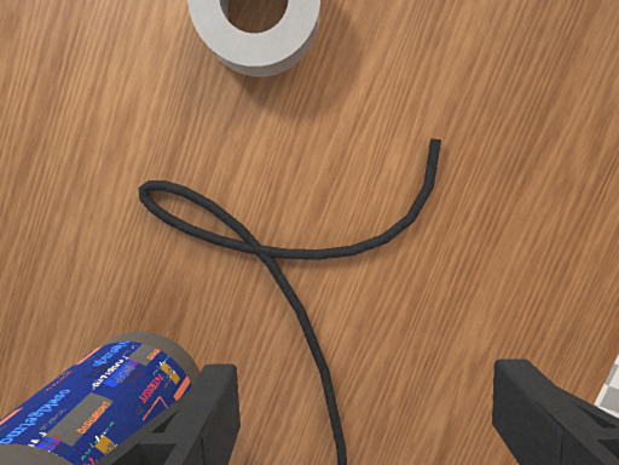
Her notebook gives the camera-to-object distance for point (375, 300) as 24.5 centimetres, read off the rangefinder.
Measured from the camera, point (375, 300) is 24.5 centimetres away.
